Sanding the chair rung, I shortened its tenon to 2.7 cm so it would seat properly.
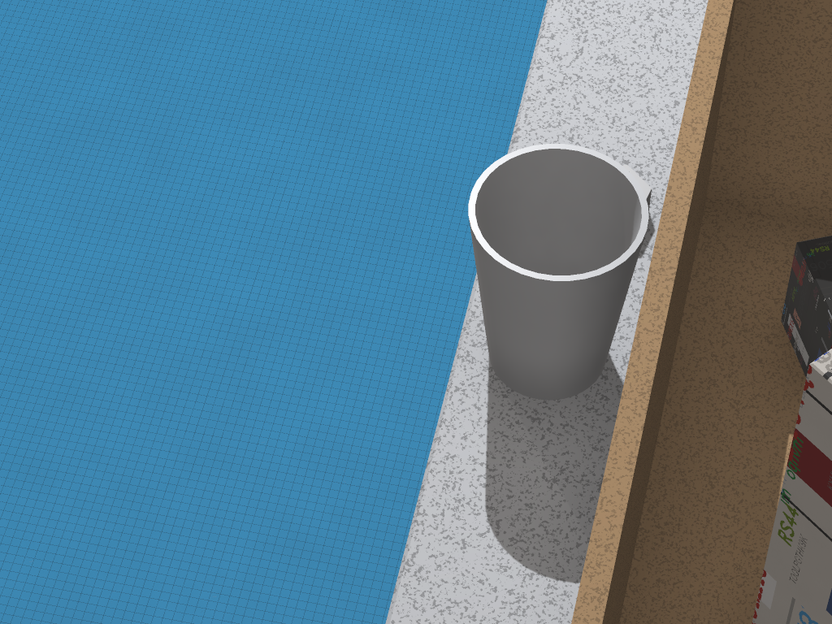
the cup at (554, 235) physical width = 7.2 cm
